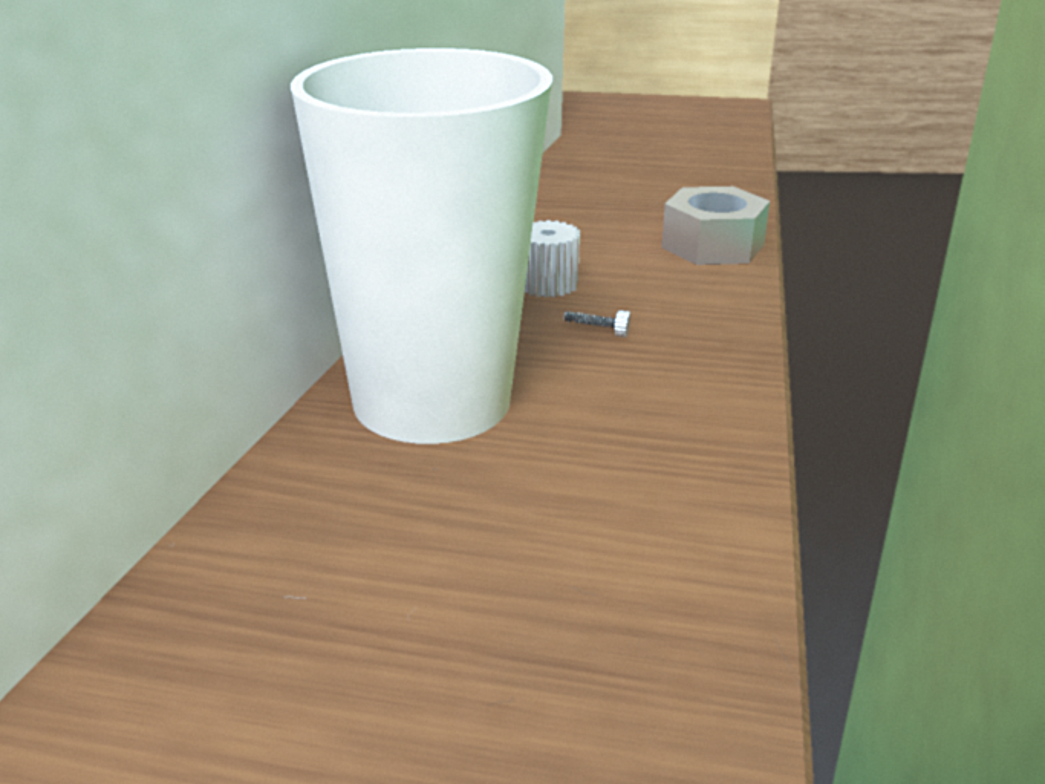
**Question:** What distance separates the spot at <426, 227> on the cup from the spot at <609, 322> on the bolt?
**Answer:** 12.4 cm

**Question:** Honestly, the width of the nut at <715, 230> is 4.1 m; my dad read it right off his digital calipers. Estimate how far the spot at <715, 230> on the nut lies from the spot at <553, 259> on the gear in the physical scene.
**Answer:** 7.4 cm

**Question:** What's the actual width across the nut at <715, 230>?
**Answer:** About 4.1 cm, going by the photo. Is 4.1 m a typo?

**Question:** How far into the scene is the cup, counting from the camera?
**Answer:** 30.9 cm

